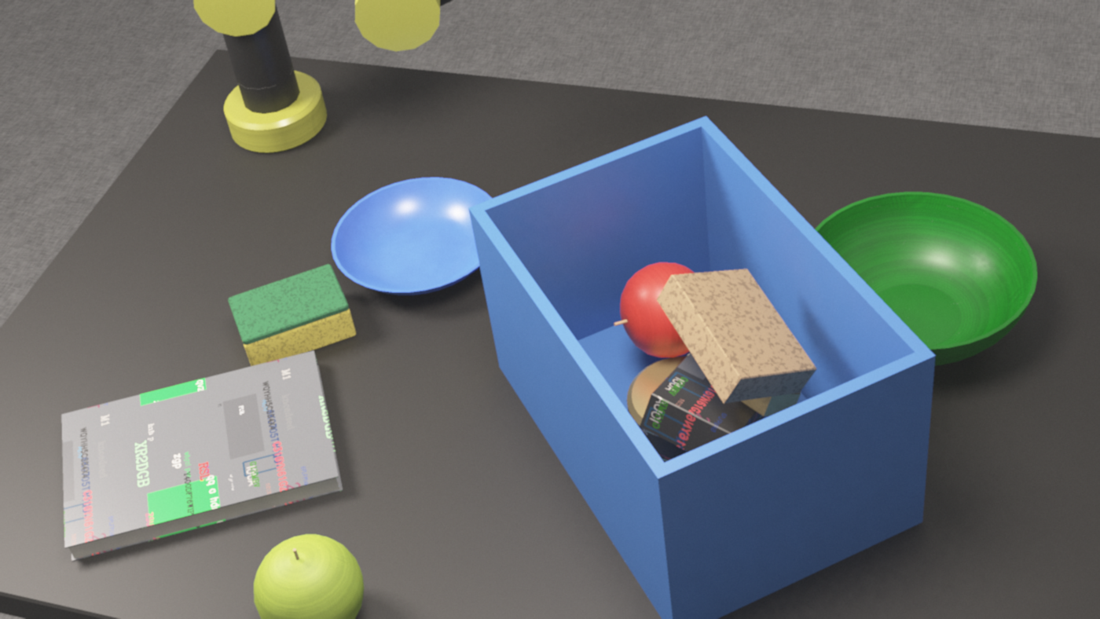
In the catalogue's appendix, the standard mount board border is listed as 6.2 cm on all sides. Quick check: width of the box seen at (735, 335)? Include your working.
Distance: about 110.6 cm
Opposite edges: (695, 273), (776, 395)
Size in pixels = sqrt((776 - 695)^2 + (395 - 273)^2) = 146 px
Focal length: about 1590 px
True size = distance * size in pixels / focal length = 110.6 * 146 / 1590 = 10.2 cm
